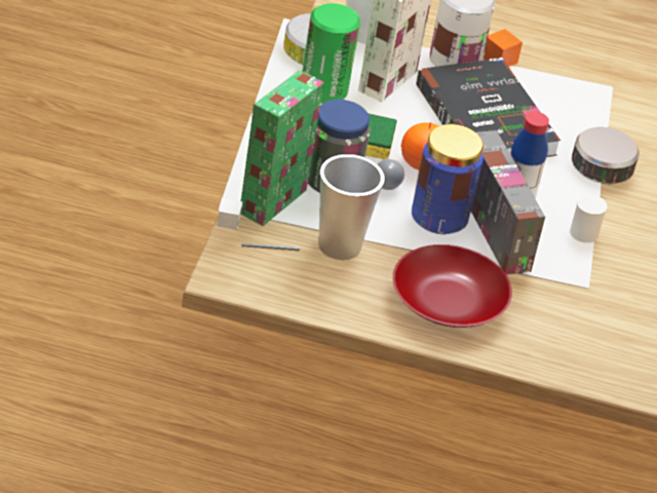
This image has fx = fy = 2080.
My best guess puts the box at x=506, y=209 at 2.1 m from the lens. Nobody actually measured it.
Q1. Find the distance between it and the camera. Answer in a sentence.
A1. The box at x=506, y=209 has a depth from the camera of 2.53 m.

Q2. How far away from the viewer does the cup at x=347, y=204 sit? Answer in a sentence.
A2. The camera is separated from the cup at x=347, y=204 by 2.47 m.

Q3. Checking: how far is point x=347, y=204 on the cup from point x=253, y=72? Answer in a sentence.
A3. The vector from point x=347, y=204 on the cup to point x=253, y=72 has a length of 1.52 m.

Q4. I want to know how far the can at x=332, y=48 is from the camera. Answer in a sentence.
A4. The distance from the camera to the can at x=332, y=48 is 2.71 m.

